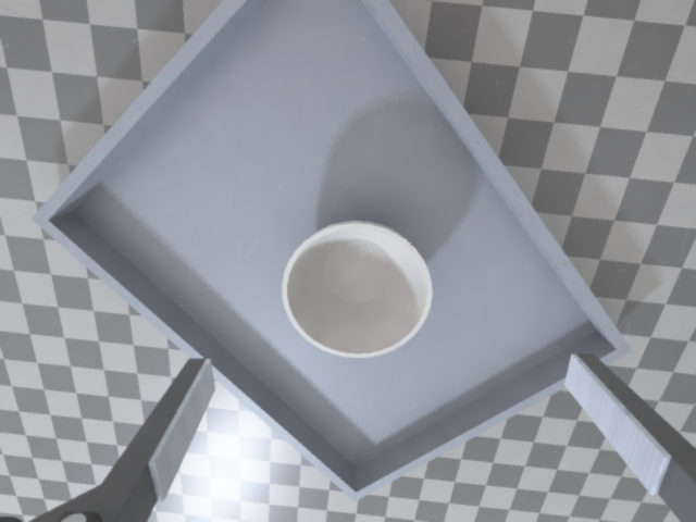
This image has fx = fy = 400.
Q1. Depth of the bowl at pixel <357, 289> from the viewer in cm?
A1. 27.2 cm

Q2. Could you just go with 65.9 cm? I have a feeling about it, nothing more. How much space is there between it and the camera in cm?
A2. 27.2 cm

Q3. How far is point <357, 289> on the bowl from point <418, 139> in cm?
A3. 10.5 cm

